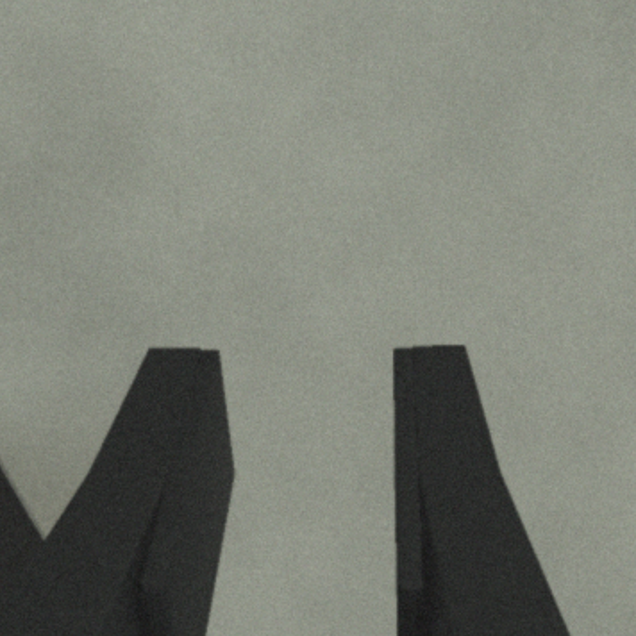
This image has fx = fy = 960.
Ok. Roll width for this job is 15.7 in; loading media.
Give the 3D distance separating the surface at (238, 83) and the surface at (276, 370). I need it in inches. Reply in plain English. Estimated: 2.1 in.
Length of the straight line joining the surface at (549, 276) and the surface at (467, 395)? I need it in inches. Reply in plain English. 2.9 in
